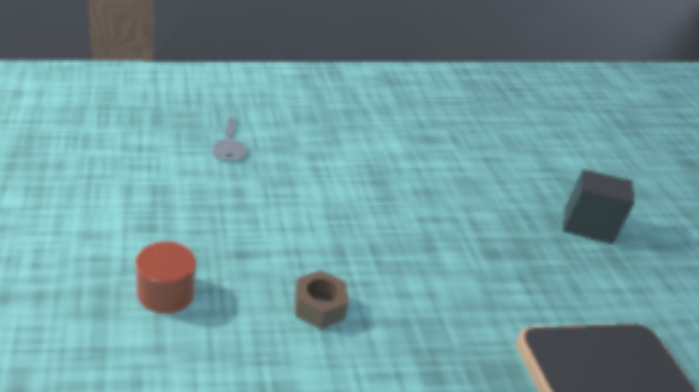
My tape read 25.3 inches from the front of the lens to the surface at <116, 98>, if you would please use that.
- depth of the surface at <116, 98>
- 25.3 inches
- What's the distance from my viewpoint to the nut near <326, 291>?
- 19.2 inches
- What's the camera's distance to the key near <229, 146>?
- 23.8 inches
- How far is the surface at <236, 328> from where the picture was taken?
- 18 inches
